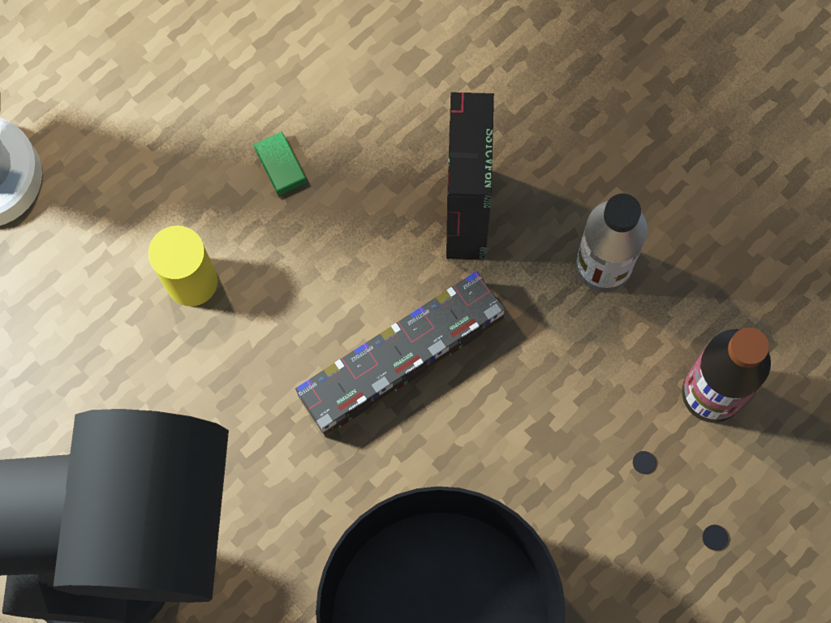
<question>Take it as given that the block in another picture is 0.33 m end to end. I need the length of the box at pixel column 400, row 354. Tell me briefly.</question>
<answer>Roughly 0.2 m.</answer>
